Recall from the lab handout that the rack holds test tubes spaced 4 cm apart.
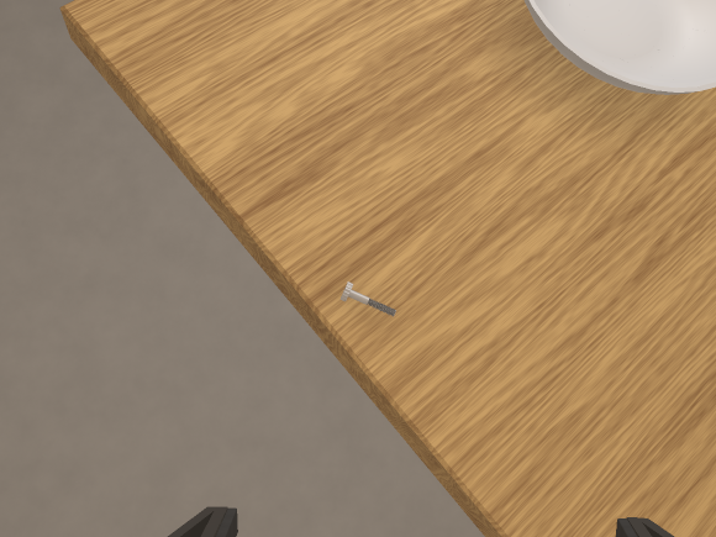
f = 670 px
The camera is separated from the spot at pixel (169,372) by 116 cm.
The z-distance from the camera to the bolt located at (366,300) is 33 cm.
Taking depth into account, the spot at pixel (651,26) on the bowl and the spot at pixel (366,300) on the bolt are 27 cm apart.
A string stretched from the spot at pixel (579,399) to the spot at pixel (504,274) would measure 7 cm.
